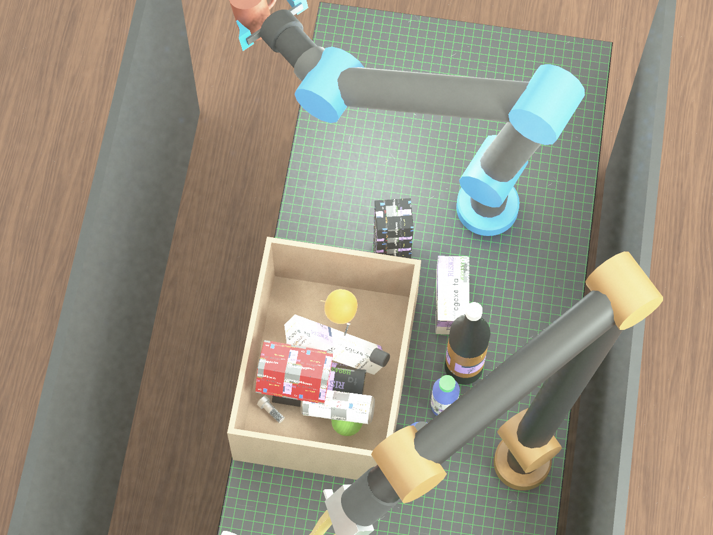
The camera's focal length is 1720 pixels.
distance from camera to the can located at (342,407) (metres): 3.2
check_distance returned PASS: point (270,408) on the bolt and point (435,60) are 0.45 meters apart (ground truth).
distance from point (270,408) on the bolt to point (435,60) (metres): 0.45
